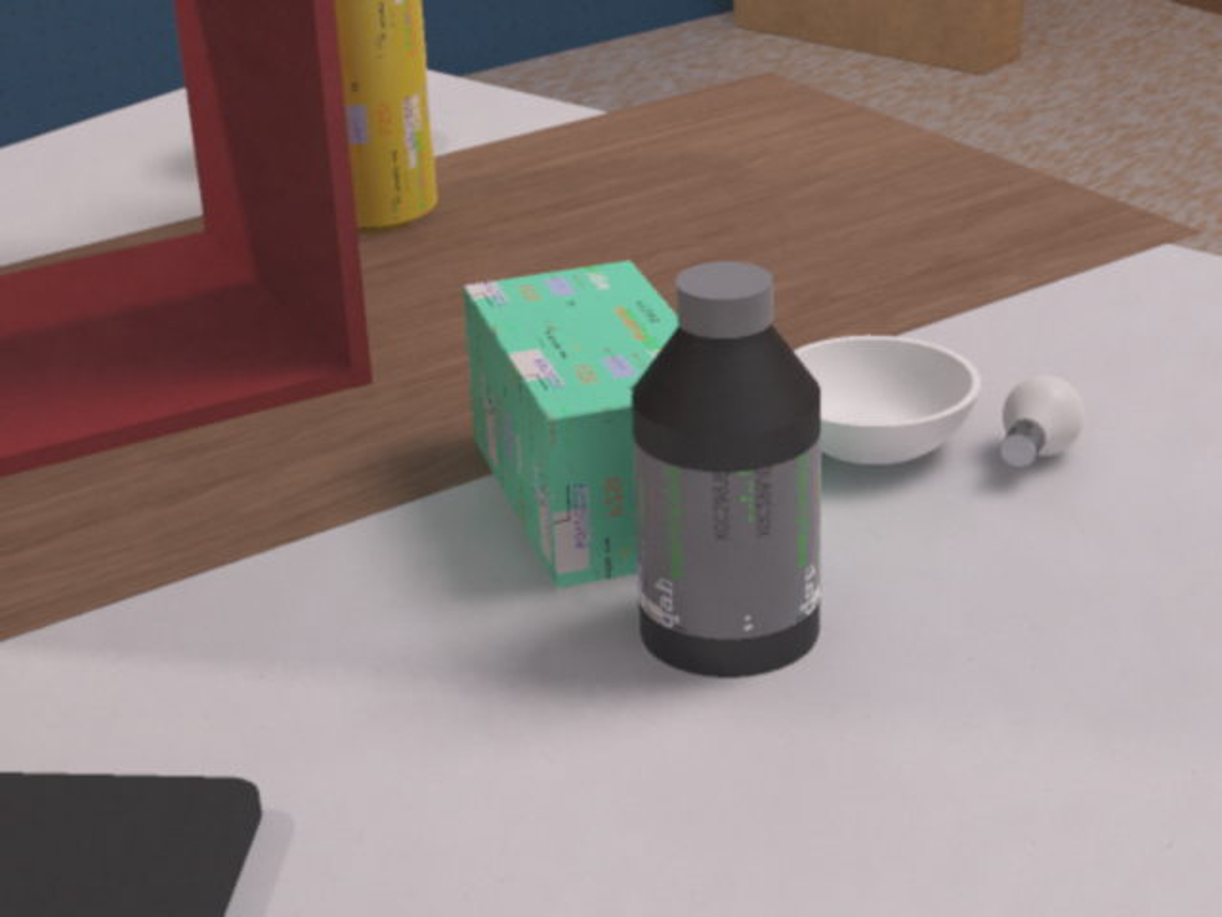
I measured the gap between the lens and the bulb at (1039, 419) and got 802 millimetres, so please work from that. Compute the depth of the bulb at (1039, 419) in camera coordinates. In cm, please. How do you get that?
Distance from the camera ≈ 80.2 cm (given)
Answer: 80.2 cm
